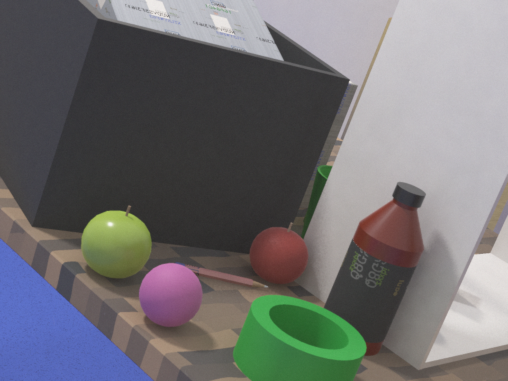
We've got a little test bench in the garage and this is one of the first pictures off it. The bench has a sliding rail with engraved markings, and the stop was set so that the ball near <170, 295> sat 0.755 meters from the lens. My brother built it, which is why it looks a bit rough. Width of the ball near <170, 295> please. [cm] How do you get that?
Depth = 75.5 cm (your figure)
Edge pixels: (142, 309), (198, 281)
Apparent size = sqrt((198 - 142)**2 + (309 - 281)**2) = 63 px
Focal length ~ 1100 px
Real size = depth * apparent size / focal length = 75.5 * 63 / 1100 = 4.3 cm
